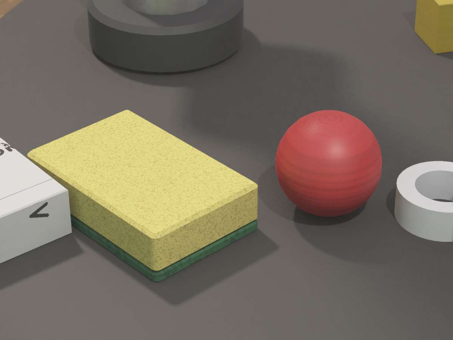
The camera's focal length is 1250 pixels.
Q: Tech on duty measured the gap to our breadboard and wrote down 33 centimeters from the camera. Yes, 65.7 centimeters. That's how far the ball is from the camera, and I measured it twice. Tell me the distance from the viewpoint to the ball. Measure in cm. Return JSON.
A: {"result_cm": 65.7}
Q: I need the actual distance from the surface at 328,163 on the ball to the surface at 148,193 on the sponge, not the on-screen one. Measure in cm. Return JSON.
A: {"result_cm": 9.6}
